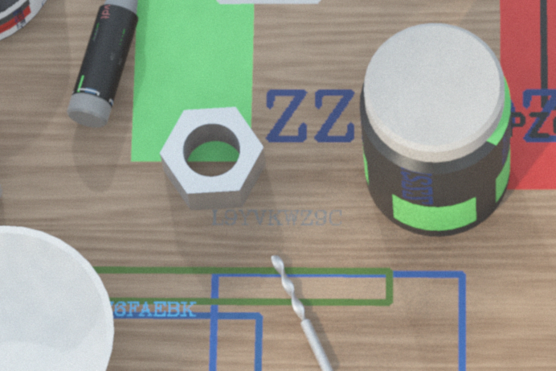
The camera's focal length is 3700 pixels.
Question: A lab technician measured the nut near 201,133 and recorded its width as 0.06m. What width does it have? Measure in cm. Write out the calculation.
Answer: Physical size = 6.0 cm (given)
There's nothing to calculate: the width is 6.0 cm.
